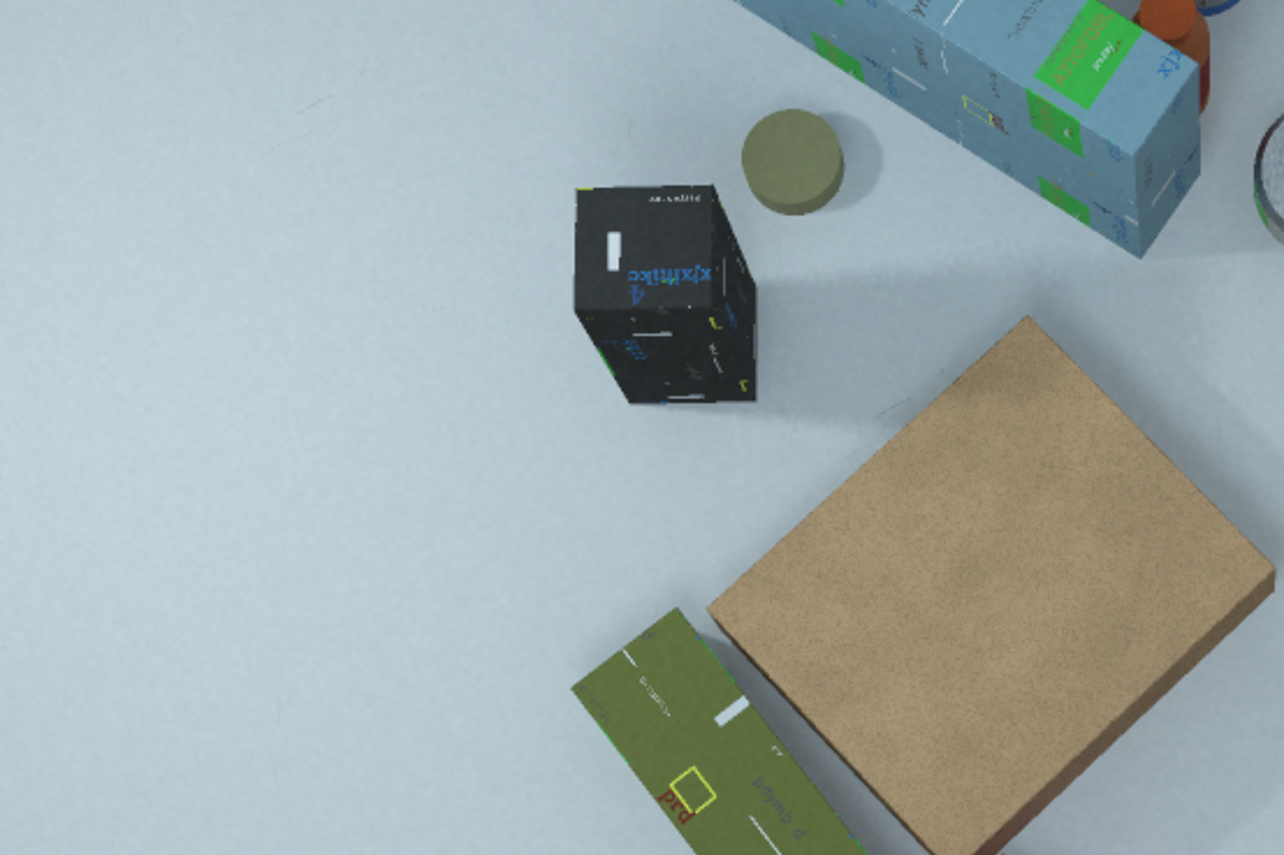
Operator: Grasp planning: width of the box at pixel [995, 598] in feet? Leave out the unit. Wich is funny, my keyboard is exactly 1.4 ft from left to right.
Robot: 0.7
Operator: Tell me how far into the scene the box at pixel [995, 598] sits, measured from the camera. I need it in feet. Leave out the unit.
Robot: 6.6
